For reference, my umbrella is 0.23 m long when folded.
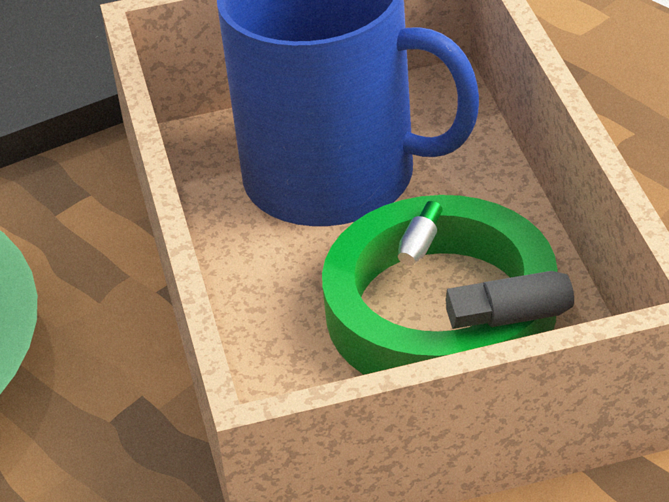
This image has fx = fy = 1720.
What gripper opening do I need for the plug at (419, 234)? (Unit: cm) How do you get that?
Depth ≈ 78.1 cm
Endpoints: (408, 226), (432, 239)
Apparent size = √((432 − 408)² + (239 − 226)²) = 27 px
Actual size = depth × apparent size ÷ focal length = 78.1 × 27 ÷ 1720 = 1.2 cm
